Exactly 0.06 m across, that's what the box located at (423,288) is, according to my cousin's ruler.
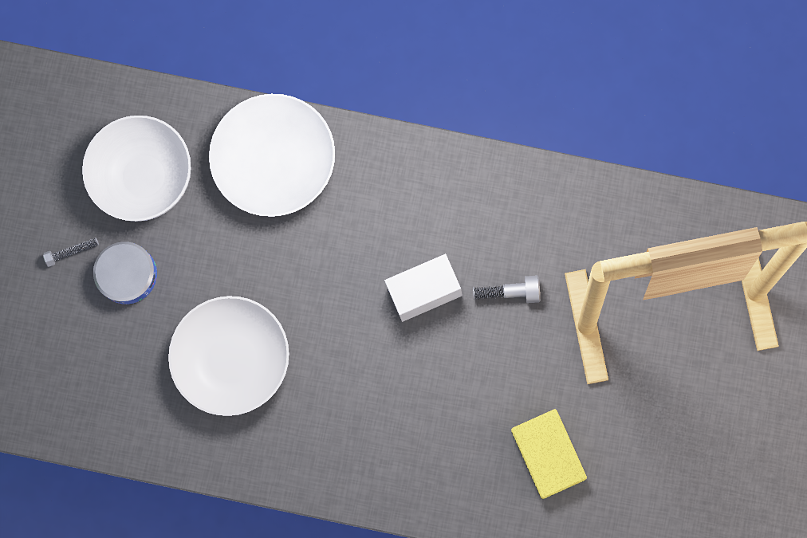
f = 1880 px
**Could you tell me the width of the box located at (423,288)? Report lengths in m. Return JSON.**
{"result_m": 0.06}

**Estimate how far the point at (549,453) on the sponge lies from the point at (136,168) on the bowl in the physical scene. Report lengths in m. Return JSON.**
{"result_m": 0.71}

